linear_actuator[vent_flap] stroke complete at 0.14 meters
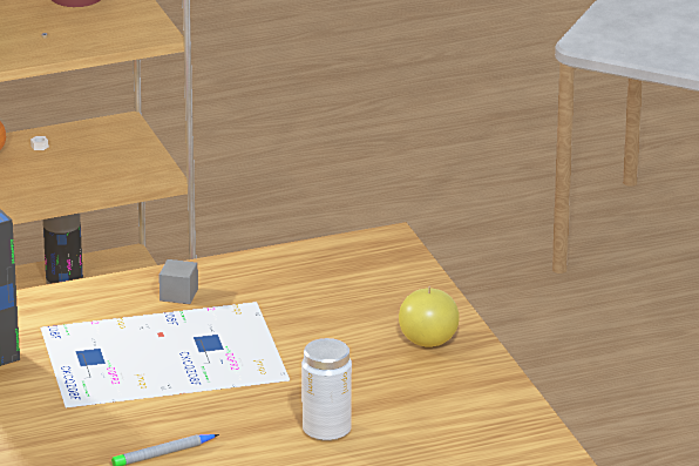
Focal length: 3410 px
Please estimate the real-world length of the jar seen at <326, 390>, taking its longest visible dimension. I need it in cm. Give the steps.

Depth ≈ 430.6 cm
Opposite edges: (327, 338), (327, 440)
Apparent span = 440 - 338 = 102 px
True span = depth * apparent span / focal length = 430.6 * 102 / 3410 = 12.9 cm
